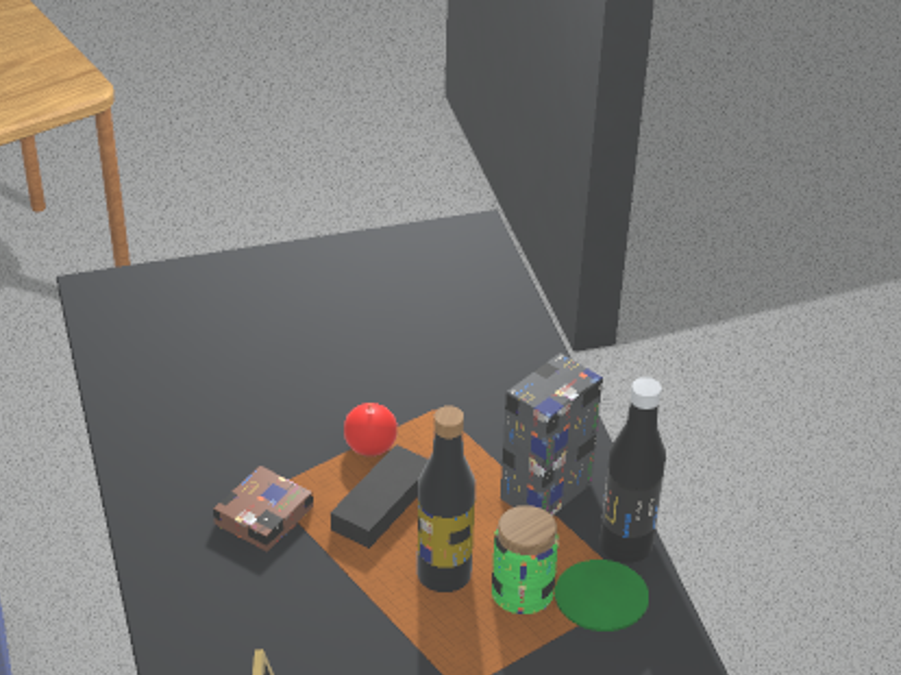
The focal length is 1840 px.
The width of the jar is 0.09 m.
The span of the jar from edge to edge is 0.09 m.
